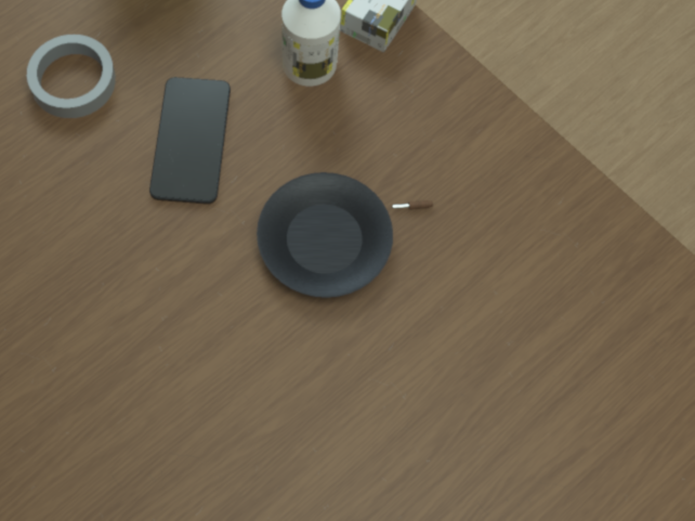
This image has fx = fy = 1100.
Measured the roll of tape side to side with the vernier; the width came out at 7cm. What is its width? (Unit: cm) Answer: 7 centimetres
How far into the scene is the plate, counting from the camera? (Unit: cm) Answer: about 86.5 centimetres
